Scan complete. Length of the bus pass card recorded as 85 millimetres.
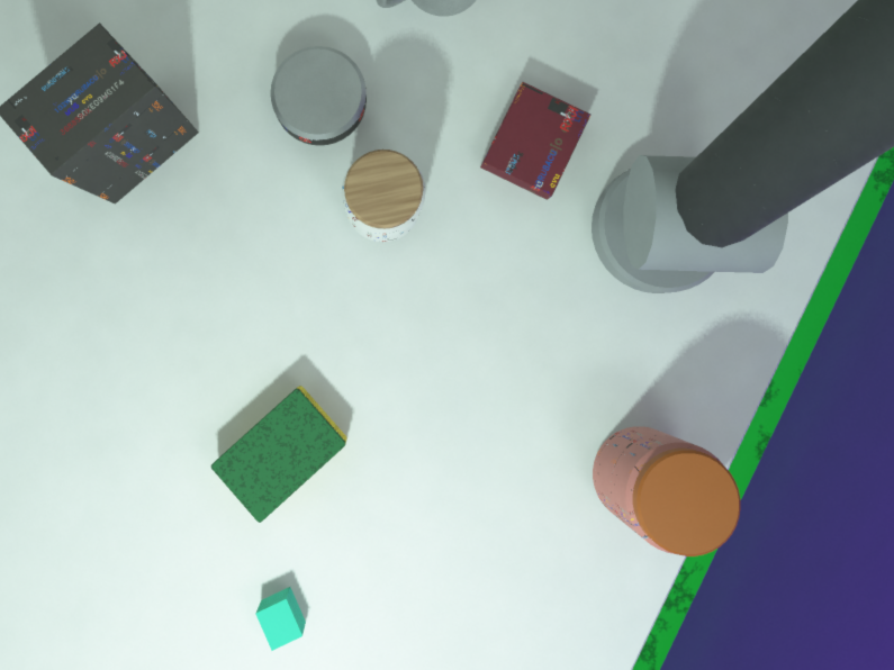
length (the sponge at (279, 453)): 103 millimetres
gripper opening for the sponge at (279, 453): 64 millimetres
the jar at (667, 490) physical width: 81 millimetres
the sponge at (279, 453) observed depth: 765 millimetres
